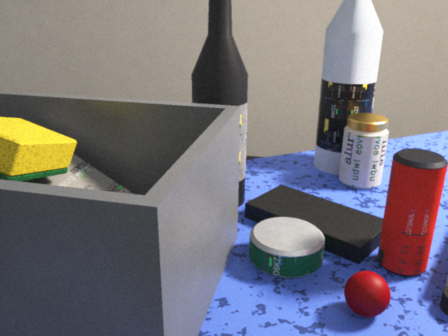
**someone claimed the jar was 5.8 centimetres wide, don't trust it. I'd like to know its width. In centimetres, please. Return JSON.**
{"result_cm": 6.3}

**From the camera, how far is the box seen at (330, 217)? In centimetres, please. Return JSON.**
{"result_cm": 57.7}

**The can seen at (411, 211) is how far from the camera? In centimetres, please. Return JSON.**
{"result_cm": 46.6}

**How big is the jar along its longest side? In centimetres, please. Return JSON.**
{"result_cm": 11.8}

